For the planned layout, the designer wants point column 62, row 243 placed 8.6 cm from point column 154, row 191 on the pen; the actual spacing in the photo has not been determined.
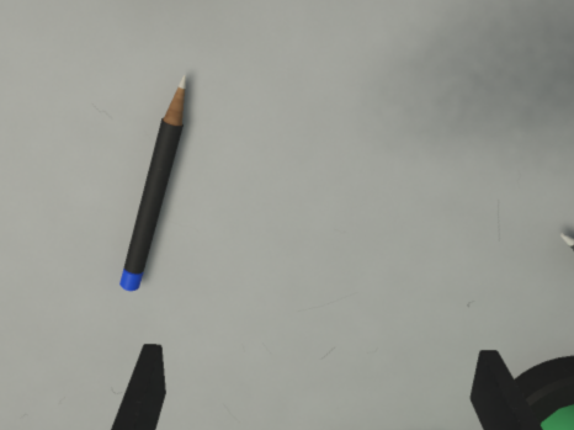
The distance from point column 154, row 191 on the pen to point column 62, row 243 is 6.4 cm.
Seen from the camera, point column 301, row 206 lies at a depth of 28.5 cm.
